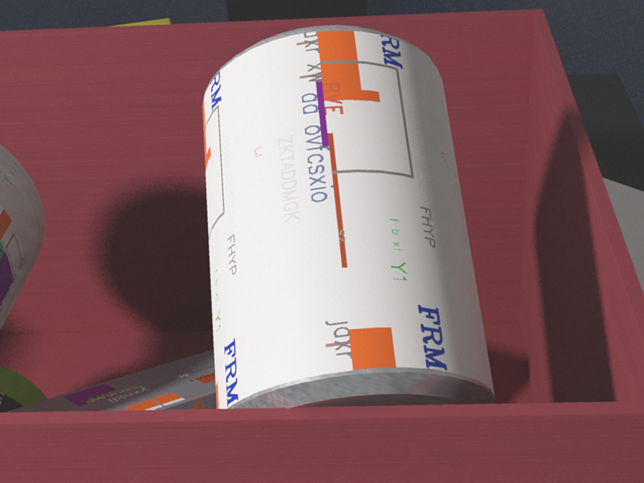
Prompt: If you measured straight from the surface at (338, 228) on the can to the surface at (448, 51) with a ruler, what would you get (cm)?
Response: ~22.6 cm

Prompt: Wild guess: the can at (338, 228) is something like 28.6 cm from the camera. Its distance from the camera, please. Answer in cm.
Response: ~27.8 cm

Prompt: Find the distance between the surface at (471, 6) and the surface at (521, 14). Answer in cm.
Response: ~229.5 cm

